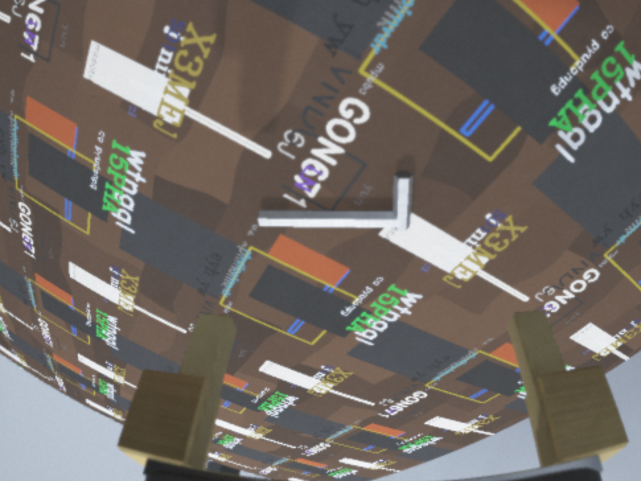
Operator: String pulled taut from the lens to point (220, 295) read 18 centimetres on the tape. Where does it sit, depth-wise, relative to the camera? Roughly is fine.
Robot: 18 centimetres
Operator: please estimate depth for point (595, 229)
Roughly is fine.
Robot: 13 centimetres
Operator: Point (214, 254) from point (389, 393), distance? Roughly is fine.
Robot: 14 centimetres
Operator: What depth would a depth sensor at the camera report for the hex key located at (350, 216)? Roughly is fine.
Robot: 13 centimetres
